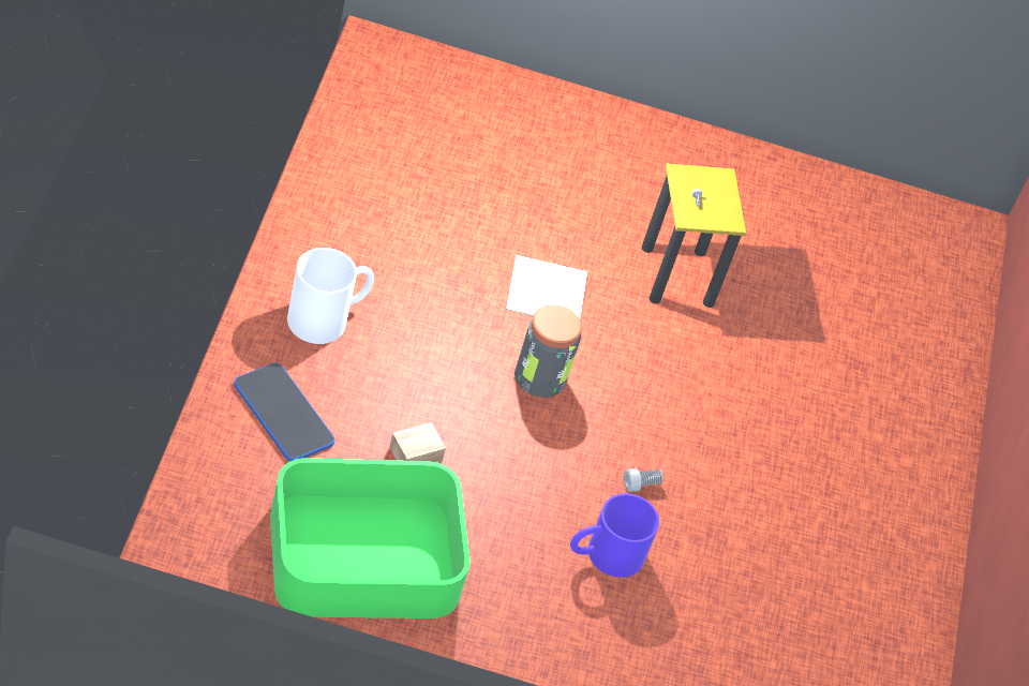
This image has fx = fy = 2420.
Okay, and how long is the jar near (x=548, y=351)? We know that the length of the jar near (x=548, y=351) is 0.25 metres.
0.25 metres.
